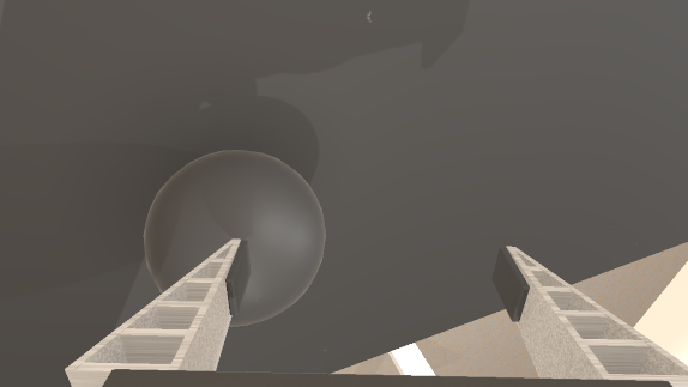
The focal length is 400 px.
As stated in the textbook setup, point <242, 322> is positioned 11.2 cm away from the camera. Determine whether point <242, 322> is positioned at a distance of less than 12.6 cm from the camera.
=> Yes
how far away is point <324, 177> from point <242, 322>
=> Approx. 6.7 cm
